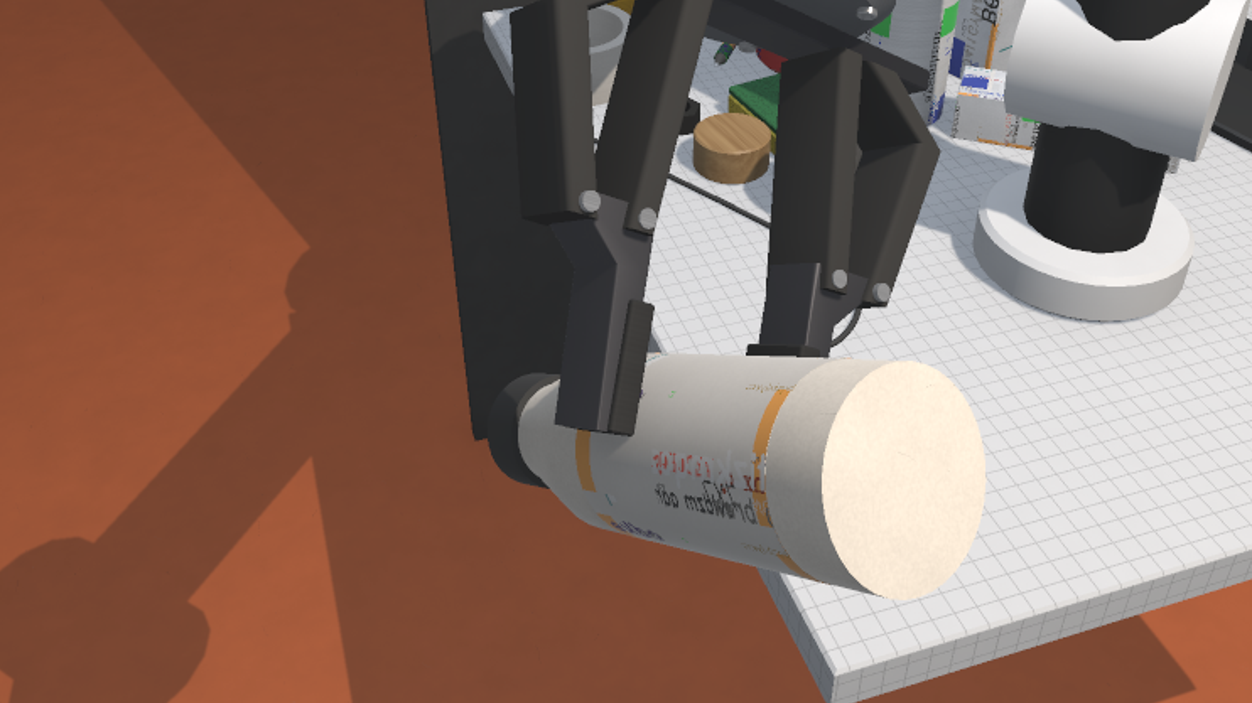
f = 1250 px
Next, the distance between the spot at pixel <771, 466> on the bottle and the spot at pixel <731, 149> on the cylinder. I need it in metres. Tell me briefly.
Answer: About 0.671m.
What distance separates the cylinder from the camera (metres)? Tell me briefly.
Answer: Close to 0.892m.
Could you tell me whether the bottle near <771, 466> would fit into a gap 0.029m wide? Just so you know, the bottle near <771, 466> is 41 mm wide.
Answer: No
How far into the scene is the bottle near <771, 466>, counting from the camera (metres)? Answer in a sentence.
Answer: That's 0.229m.
